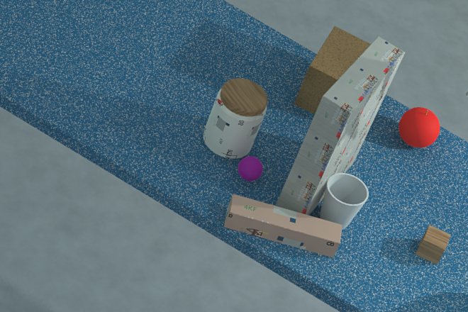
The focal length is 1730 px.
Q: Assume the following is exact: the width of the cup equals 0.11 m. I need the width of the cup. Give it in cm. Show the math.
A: Real size ≈ 11.0 cm, as given
So the width is 11.0 cm.
